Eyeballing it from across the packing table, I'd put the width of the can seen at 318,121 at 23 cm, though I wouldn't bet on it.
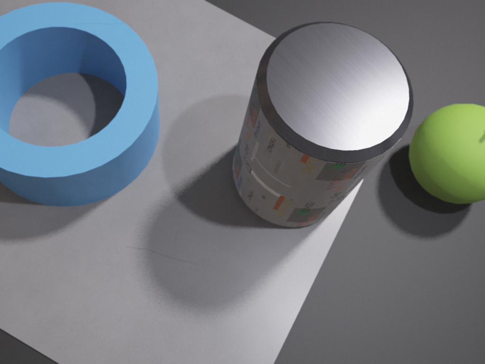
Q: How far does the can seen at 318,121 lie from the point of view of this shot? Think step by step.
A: True span ≈ 7.1 cm
Edge pixels: (257, 70), (367, 173)
Span in the image = √((367 − 257)² + (173 − 70)²) = 151 px
Focal length ≈ 520 px
Distance from the camera = focal length × true span ÷ span in the image = 520 × 7.1 ÷ 151 = 24.5 cm
